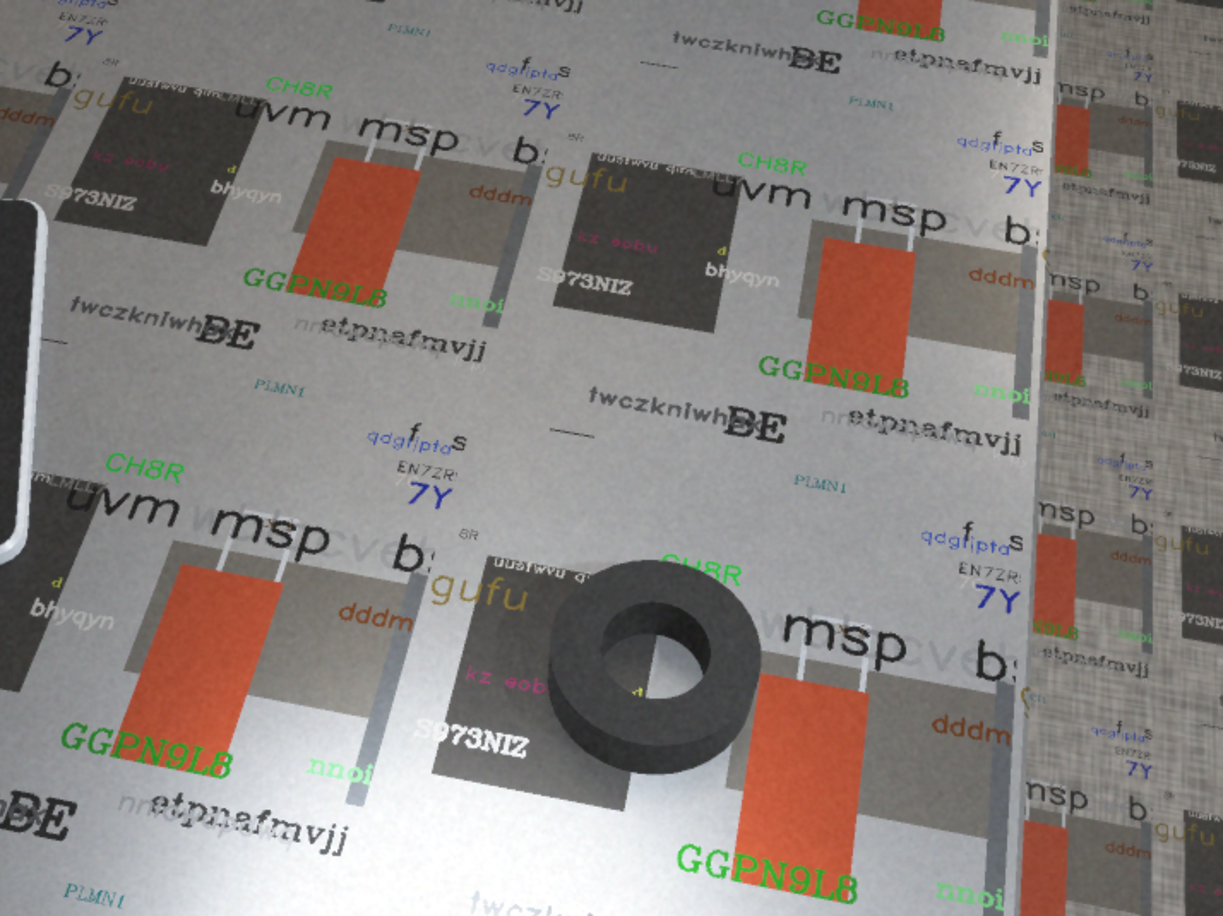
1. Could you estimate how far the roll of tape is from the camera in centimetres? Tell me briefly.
About 48.2 cm.
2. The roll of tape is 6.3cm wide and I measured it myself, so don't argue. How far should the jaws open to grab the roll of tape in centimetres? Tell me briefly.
You said it's 6.3 cm.
